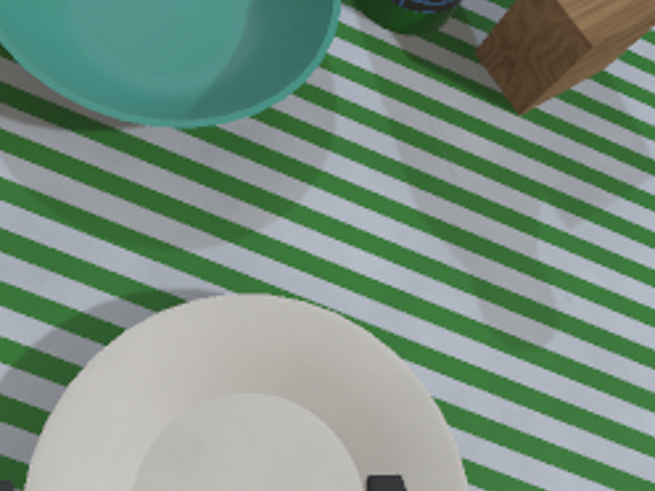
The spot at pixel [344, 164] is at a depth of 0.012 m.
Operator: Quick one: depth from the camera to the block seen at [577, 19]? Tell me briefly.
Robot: It's 0.283 m away.
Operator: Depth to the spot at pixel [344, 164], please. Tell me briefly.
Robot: 0.012 m can't be right. It looks like about 0.284 m.
